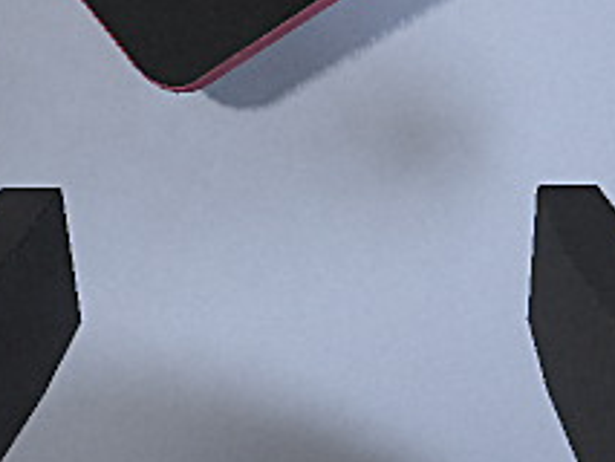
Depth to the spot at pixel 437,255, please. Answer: Somewhere near 17.4cm.
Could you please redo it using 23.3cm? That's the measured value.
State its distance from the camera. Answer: Depth: 23.3cm.
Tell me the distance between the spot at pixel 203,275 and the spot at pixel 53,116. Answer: Straight line: 6cm.
